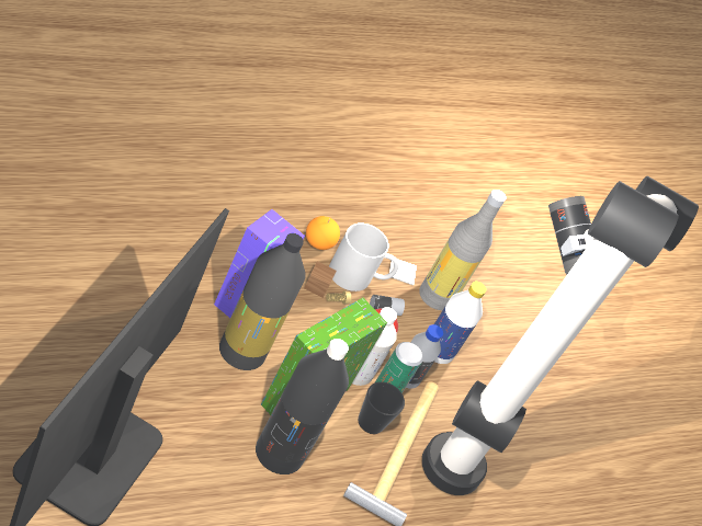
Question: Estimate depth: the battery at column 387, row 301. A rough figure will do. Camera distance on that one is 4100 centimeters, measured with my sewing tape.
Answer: About 255 centimeters, going by the photo. Is 4100 centimeters a typo?

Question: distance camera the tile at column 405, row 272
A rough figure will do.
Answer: About 266 centimeters

